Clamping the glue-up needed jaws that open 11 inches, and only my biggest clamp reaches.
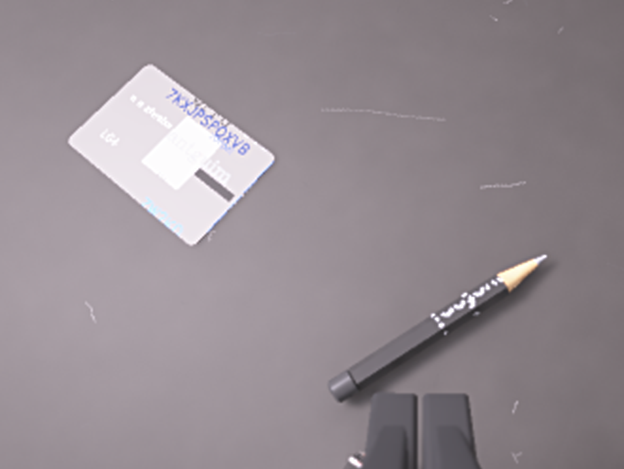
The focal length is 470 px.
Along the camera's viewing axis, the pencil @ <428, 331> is 7 inches out.
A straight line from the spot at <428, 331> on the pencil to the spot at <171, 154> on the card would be 6 inches long.
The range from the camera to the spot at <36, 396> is 8 inches.
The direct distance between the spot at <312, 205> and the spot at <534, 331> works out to 4 inches.
